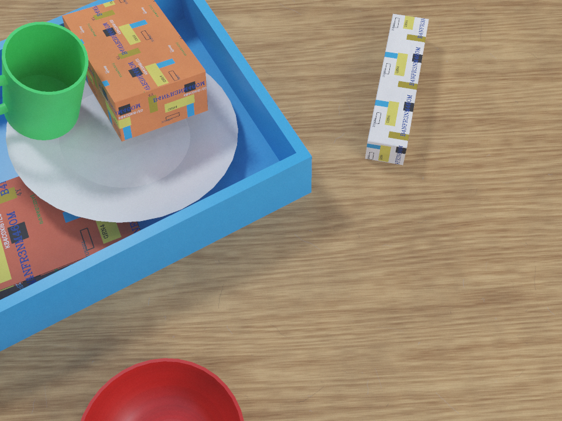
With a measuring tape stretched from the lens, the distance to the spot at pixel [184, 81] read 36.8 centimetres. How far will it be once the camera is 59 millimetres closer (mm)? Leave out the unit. 309
